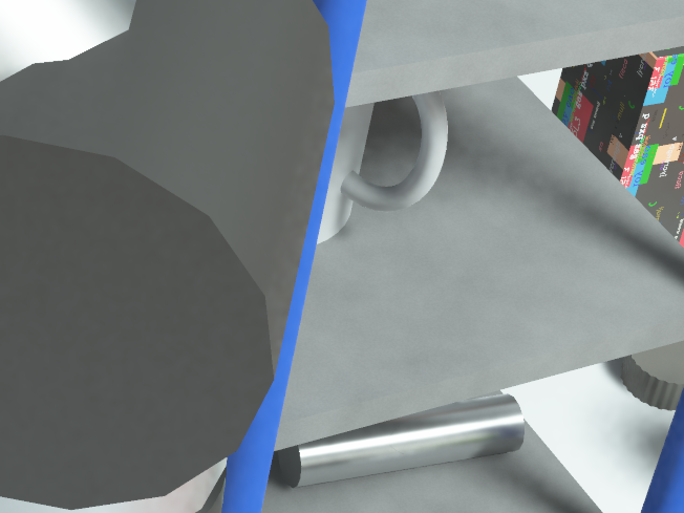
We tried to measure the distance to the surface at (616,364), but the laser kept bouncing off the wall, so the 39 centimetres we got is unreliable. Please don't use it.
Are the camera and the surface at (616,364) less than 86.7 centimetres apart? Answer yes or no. no
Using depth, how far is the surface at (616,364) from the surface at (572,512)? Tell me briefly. Roughly 13 centimetres.
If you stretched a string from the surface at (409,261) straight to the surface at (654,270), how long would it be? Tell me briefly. Approximately 10.3 centimetres.
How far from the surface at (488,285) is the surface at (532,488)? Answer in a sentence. It comes to 16.9 centimetres.
